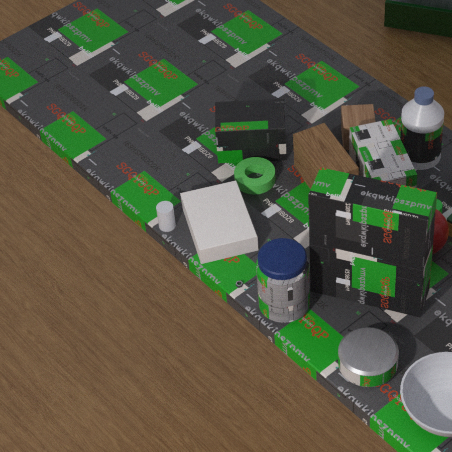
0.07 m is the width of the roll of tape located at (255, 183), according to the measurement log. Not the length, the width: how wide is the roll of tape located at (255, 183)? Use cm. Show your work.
Actual span ≈ 7.0 cm, as given
There's nothing to calculate: the width is 7.0 cm.
